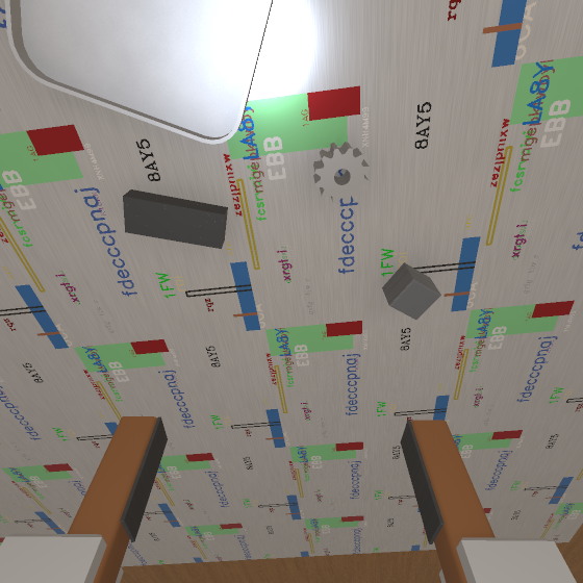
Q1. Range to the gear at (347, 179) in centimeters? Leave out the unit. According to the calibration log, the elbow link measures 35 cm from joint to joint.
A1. 24.5

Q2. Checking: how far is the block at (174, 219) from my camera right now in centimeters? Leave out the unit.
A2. 26

